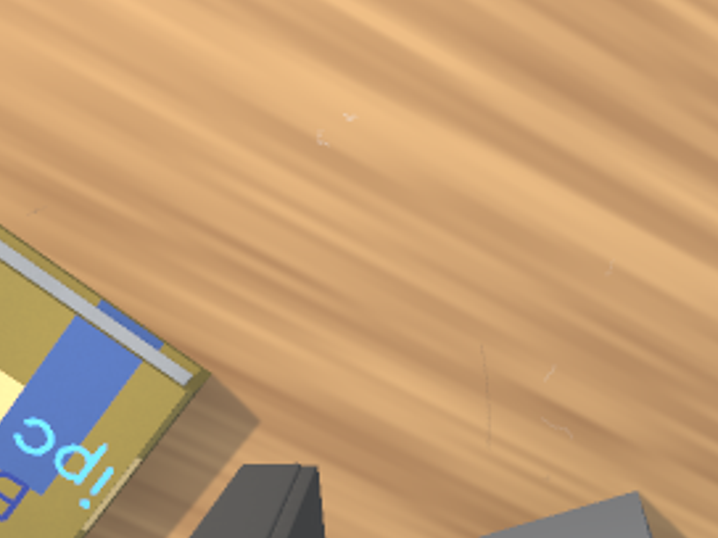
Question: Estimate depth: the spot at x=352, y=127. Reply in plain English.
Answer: Roughly 0.149 metres from the viewpoint.

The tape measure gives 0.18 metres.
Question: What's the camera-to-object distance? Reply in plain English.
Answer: 0.18 metres from the camera.

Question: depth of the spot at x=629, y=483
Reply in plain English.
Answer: 0.188 metres.

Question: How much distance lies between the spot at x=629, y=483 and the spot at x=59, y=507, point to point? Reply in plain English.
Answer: Straight line: 0.129 metres.

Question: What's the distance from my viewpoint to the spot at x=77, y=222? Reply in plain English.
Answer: It's 0.197 metres away.

